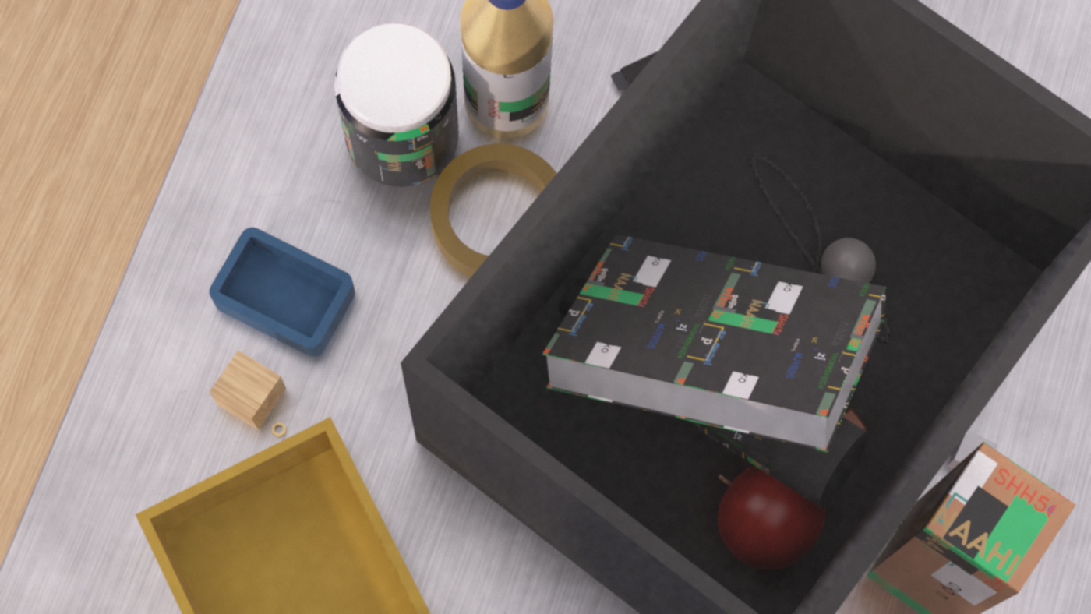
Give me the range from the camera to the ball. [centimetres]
137 cm
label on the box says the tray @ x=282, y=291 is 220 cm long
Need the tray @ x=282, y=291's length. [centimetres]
220 cm can't be right. It looks like about 10 cm.
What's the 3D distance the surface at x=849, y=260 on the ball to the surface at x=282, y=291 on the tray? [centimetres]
42 cm
